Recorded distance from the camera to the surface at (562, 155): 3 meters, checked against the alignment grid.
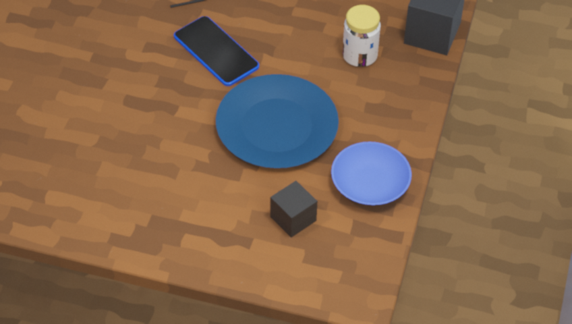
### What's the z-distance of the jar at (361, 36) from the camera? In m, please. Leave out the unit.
2.1

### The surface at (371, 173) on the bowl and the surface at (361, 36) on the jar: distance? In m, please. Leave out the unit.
0.2

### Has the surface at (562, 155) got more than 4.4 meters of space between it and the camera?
No

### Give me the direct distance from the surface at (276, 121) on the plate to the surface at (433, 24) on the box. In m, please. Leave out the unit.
0.3

